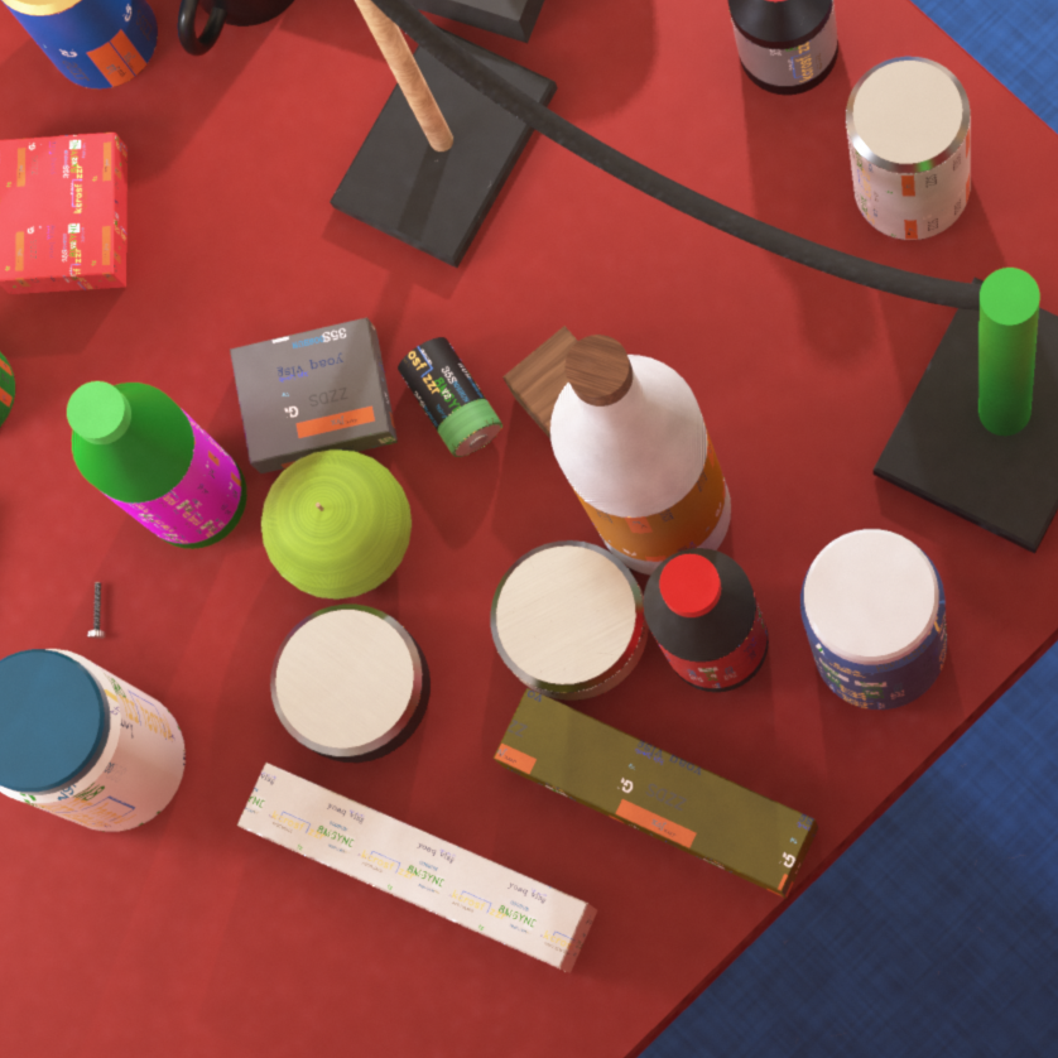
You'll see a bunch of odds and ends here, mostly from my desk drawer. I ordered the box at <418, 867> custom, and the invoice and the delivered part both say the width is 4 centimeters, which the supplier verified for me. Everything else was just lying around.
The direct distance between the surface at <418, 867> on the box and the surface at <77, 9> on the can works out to 56 centimeters.
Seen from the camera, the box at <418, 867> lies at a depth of 170 centimeters.
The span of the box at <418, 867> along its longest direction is 21 centimeters.
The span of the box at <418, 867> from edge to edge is 4 centimeters.
